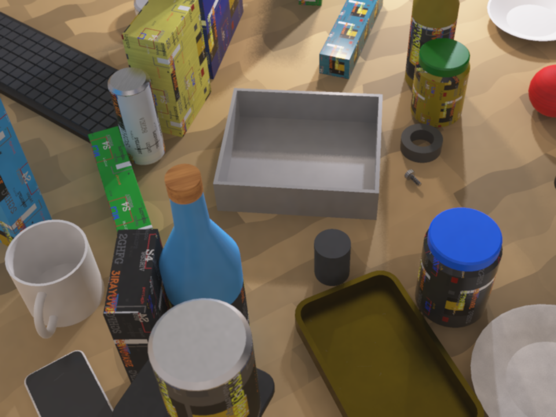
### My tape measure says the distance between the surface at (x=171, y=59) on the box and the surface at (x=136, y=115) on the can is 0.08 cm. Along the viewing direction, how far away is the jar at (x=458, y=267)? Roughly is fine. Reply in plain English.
It's roughly 0.79 meters from the lens.

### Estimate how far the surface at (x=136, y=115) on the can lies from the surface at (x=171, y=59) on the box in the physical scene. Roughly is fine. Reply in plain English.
About 0.08 meters, going by the photo. Is 0.08 cm a typo?

